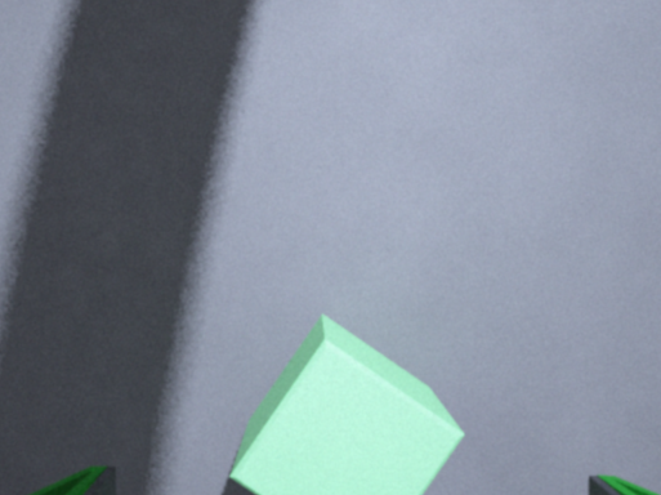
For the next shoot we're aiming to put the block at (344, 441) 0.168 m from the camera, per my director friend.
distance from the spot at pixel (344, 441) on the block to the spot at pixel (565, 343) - 0.087 m
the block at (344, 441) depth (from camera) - 0.13 m
